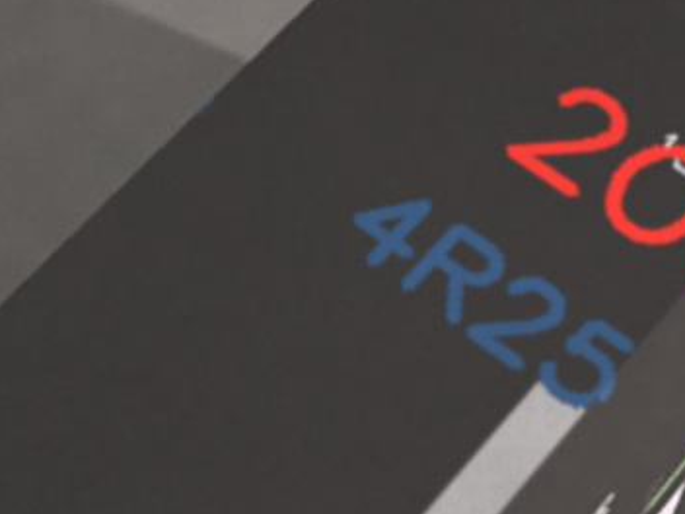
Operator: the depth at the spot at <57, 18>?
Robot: 46.4 cm
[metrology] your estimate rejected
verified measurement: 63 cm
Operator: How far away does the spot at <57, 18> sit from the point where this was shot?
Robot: 63 cm
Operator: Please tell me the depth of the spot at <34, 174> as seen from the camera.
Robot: 60.3 cm
